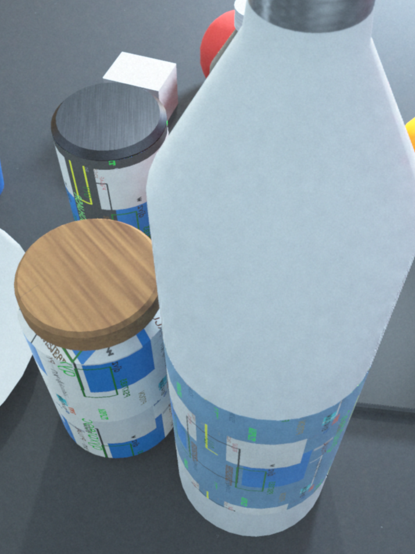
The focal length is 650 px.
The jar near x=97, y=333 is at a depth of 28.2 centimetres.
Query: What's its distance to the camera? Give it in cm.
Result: The camera is 28.2 centimetres from the jar near x=97, y=333.
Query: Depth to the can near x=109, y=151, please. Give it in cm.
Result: Depth: 39.3 centimetres.
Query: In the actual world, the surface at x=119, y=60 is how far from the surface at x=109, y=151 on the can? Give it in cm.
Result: Straight line: 20.1 centimetres.
